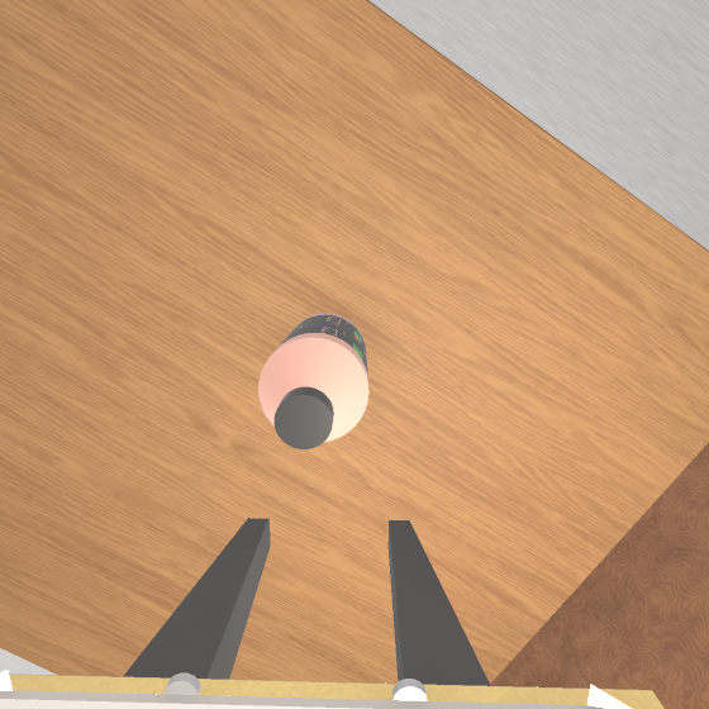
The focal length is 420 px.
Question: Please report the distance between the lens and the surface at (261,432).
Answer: around 0.39 m

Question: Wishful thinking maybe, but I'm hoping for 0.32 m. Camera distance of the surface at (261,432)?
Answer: around 0.39 m

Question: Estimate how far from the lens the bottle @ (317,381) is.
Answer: around 0.23 m

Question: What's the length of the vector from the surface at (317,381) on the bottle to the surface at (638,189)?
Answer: around 1.04 m

